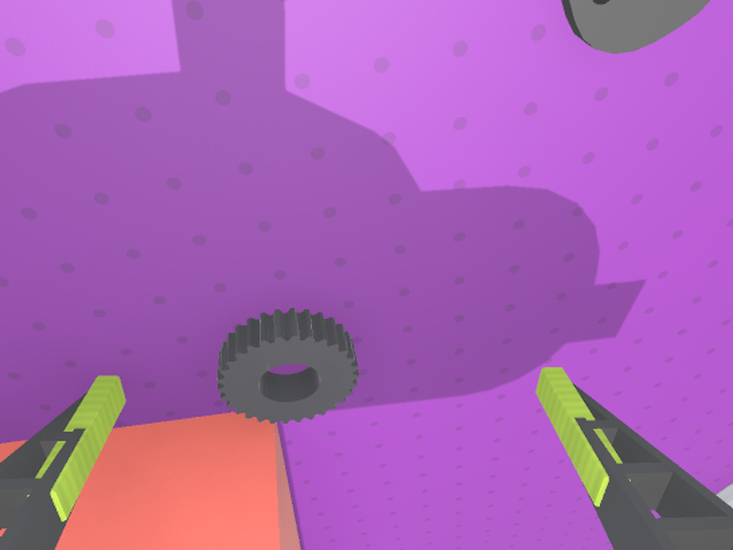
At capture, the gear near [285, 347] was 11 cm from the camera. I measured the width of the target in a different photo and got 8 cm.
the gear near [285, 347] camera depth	11 cm
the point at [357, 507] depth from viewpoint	19 cm
